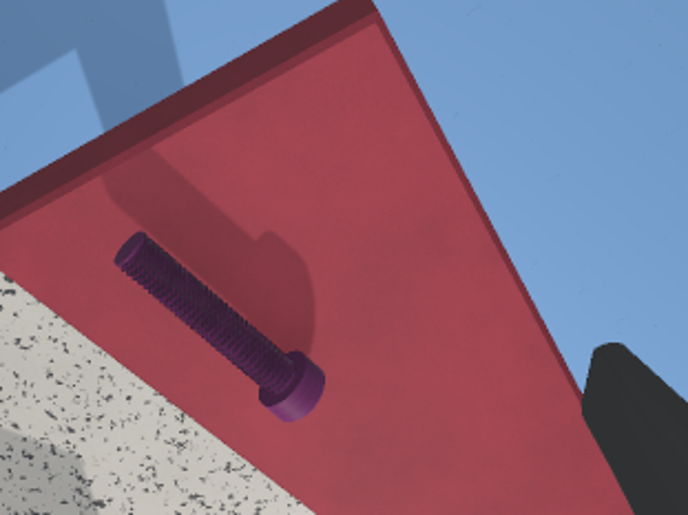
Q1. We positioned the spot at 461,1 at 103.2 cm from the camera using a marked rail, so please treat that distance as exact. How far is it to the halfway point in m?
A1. 0.516 m

